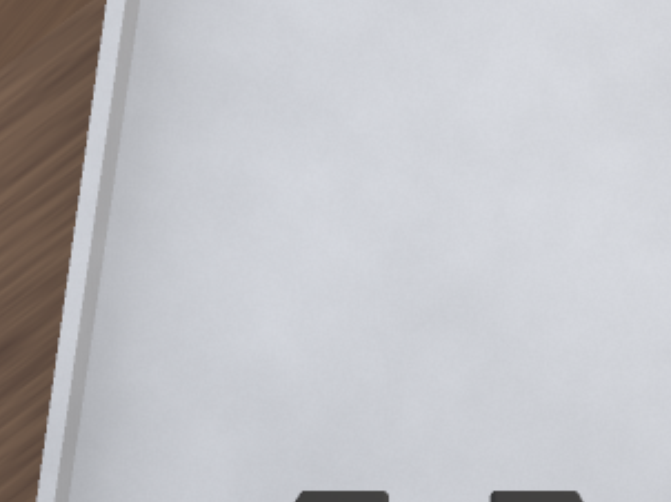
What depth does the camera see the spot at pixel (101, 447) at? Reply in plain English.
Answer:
The camera is separated from the spot at pixel (101, 447) by 350mm.
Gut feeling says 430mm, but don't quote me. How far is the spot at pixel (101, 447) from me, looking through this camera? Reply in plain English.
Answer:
The spot at pixel (101, 447) sits 350mm from the camera.
